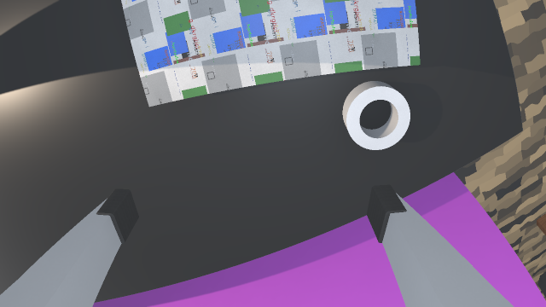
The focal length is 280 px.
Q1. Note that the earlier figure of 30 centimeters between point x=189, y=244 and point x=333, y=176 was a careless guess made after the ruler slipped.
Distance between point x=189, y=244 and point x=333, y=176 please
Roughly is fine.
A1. 18 centimeters

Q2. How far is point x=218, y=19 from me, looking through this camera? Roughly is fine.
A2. 18 centimeters

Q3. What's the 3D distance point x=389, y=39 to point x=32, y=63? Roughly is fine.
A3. 35 centimeters

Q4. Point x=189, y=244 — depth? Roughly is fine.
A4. 31 centimeters

